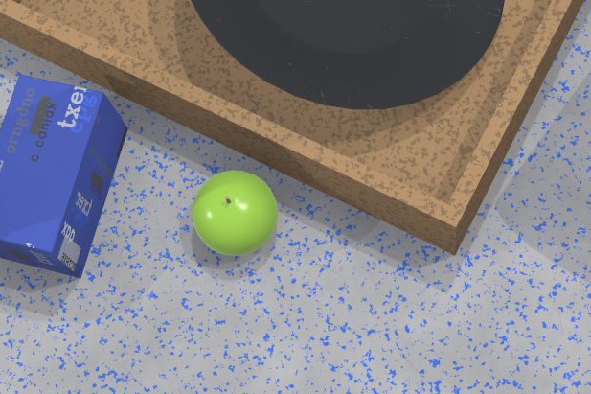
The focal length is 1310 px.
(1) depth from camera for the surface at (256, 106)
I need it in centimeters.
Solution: 96.7 cm
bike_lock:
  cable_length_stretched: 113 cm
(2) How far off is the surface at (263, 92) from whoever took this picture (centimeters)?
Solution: 97 cm
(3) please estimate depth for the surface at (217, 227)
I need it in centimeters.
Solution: 89.4 cm
